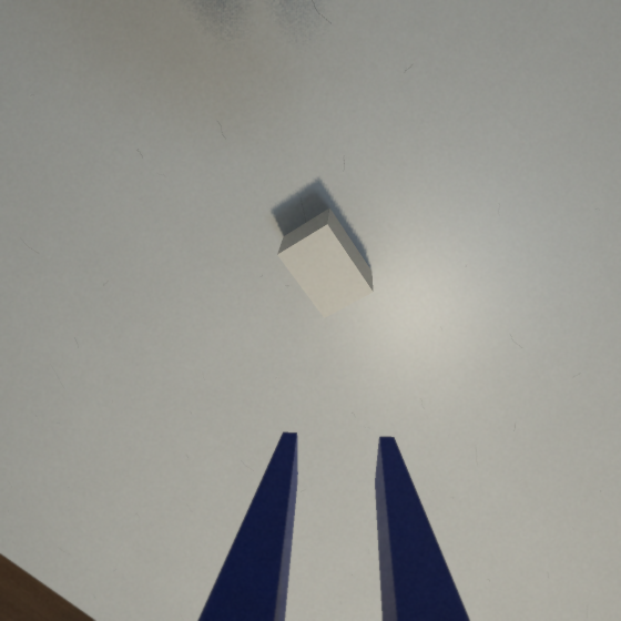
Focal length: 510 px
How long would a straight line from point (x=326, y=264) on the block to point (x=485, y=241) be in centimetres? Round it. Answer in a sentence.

The segment joining point (x=326, y=264) on the block and point (x=485, y=241) has a length of 8 centimetres.

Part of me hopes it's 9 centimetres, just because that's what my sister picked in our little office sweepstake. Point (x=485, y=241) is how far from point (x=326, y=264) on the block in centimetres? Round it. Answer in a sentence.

Measured in 3D, the distance from point (x=326, y=264) on the block to point (x=485, y=241) is 8 centimetres.

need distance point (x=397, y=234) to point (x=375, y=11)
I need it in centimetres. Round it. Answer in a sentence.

The direct distance between point (x=397, y=234) and point (x=375, y=11) works out to 9 centimetres.

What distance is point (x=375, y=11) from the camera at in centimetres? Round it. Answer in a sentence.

The z-distance from the camera to point (x=375, y=11) is 20 centimetres.

